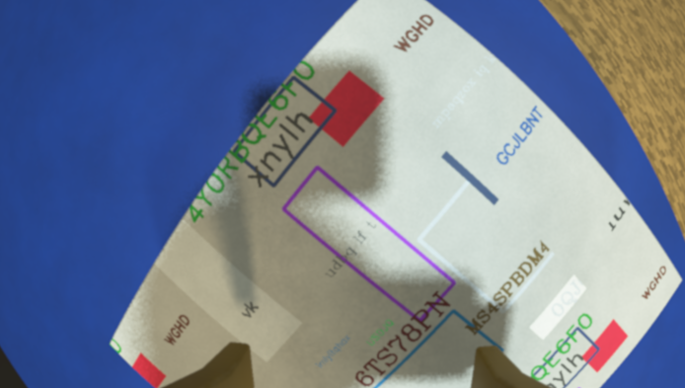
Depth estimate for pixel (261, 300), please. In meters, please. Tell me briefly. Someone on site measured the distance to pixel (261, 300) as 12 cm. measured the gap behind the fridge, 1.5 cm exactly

Depth: 0.12 metres.

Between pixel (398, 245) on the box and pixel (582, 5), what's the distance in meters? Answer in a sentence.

It comes to 1.142 metres.

